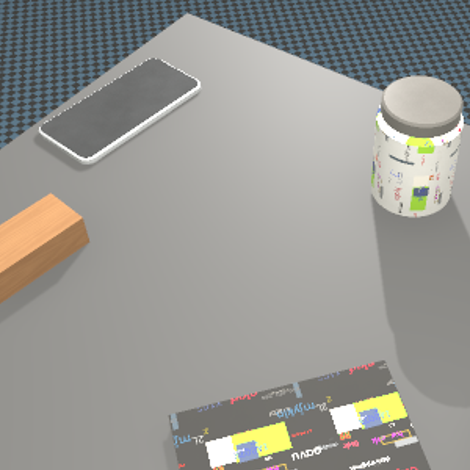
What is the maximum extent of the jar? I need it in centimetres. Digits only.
12.1
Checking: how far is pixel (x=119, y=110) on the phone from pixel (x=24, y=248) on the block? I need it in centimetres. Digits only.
20.8
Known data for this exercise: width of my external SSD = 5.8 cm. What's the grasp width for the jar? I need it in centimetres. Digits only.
6.9
